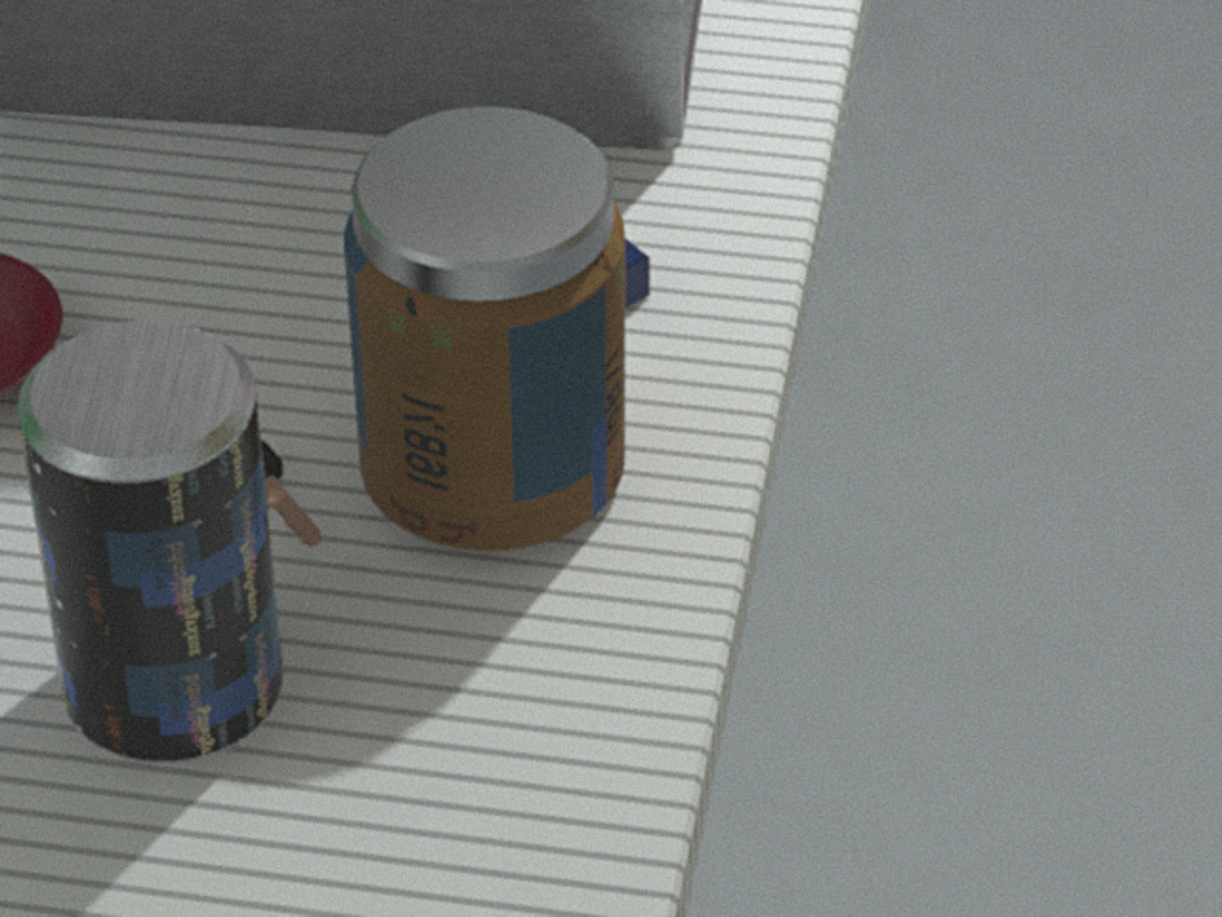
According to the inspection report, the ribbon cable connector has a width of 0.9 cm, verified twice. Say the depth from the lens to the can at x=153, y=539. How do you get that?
True size ~ 6.4 cm
Edge pixels: (41, 558), (268, 524)
Apparent size = sqrt((268 - 41)**2 + (558 - 524)**2) = 230 px
Focal length ~ 3490 px
Depth = focal length * true size / apparent size = 3490 * 6.4 / 230 = 97.1 cm
